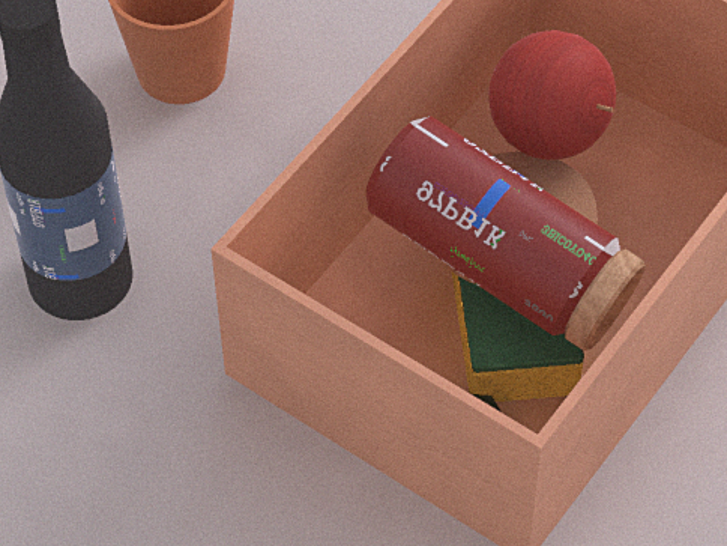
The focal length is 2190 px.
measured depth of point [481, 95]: 131.7 centimeters
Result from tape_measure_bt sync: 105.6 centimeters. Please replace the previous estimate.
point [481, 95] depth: 105.6 centimeters
